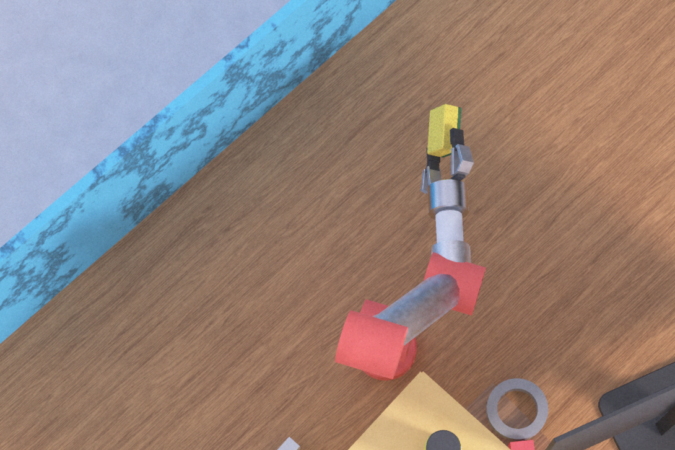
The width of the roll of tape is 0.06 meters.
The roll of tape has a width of 0.06 meters.
